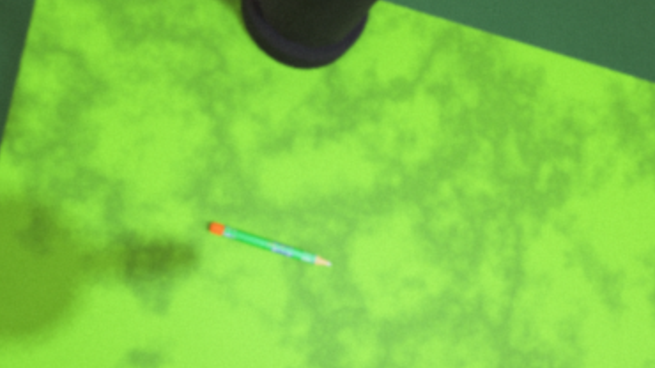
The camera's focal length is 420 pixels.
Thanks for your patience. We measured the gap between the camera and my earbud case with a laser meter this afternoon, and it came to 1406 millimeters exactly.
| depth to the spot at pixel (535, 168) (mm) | 370 |
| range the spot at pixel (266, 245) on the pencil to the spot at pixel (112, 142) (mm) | 121 |
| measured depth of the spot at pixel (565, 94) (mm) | 389 |
